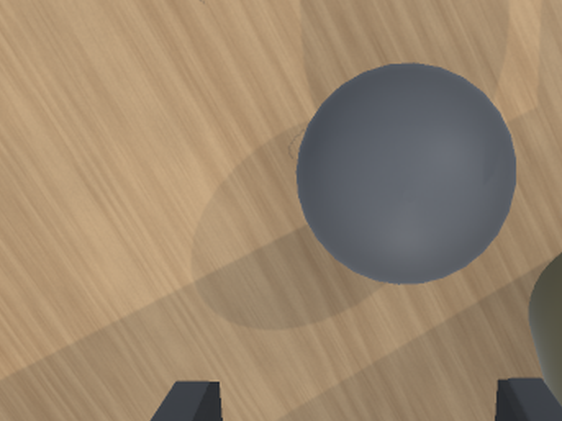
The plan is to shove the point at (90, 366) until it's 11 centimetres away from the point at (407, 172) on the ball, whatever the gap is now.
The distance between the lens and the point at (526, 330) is 19.9 centimetres.
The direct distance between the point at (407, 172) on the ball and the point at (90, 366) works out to 14.1 centimetres.
